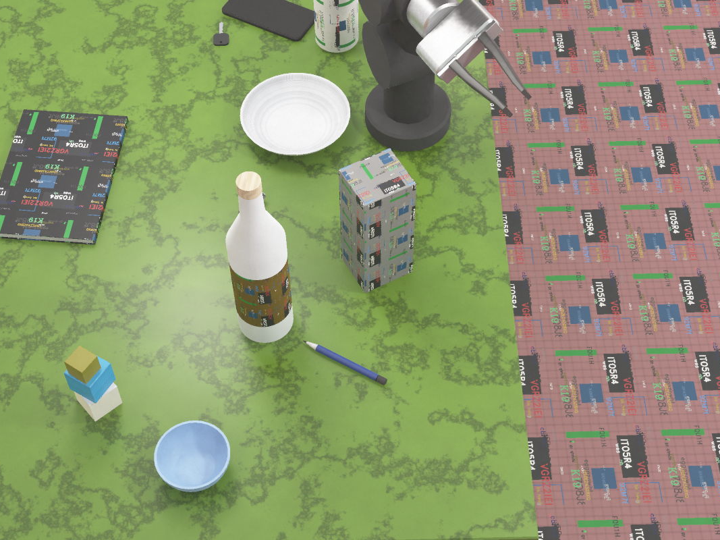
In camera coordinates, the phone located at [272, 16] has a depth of 2.06 meters.
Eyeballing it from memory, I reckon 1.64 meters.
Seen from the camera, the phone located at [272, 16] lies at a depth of 2.06 meters.
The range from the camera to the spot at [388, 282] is 1.76 meters.
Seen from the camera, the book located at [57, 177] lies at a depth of 1.86 meters.
